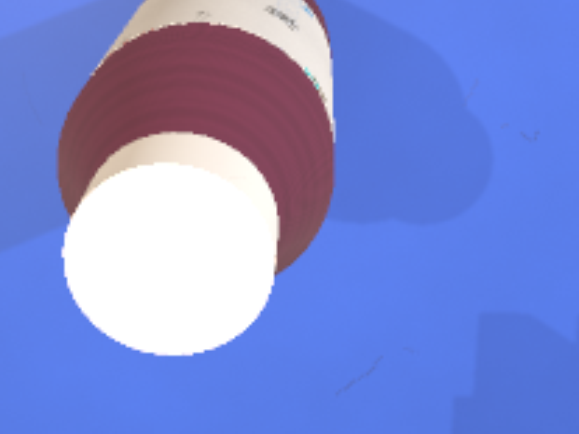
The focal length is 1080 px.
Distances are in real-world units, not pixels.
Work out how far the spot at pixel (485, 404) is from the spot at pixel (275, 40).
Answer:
About 0.144m, straight-line.
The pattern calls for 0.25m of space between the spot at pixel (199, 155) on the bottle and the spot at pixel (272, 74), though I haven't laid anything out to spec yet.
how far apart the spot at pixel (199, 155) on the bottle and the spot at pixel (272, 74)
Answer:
They're about 0.029m apart.
